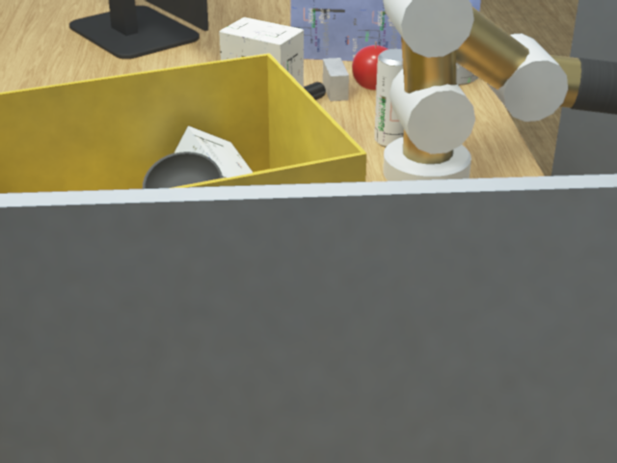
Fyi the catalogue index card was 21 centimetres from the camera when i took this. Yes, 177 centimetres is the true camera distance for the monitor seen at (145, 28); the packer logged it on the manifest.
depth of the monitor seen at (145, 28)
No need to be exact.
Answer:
177 centimetres.
